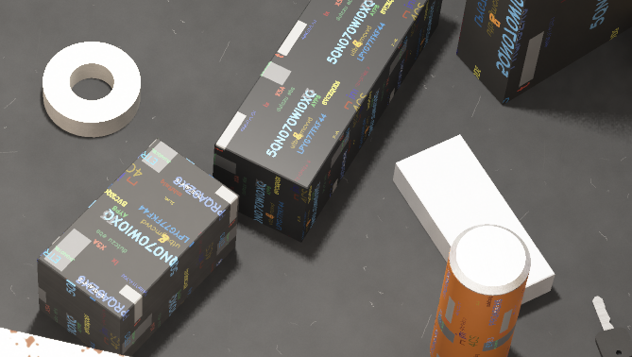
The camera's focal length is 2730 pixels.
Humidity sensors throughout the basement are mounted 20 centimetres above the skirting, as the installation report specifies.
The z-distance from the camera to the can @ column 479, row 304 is 176 centimetres.
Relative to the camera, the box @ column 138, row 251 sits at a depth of 182 centimetres.
